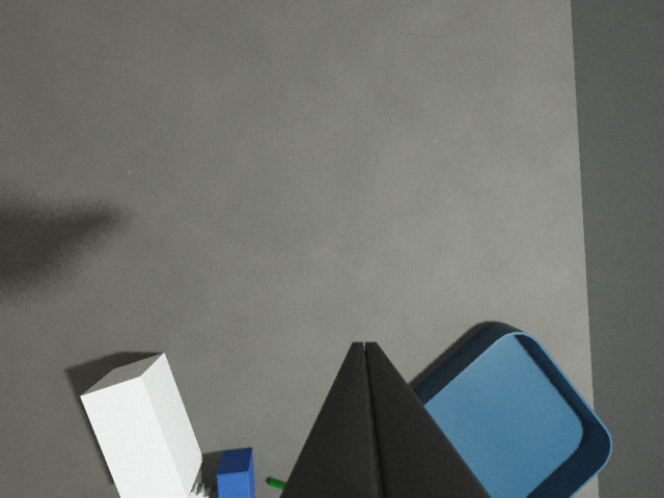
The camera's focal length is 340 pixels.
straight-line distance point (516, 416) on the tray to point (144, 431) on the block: 40.2 cm
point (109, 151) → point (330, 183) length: 22.1 cm
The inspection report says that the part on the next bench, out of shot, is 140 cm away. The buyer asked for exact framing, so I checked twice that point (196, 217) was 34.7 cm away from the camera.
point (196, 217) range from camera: 34.7 cm
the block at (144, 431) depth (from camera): 30.1 cm
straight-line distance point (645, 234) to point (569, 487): 122.4 cm
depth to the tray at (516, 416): 40.3 cm
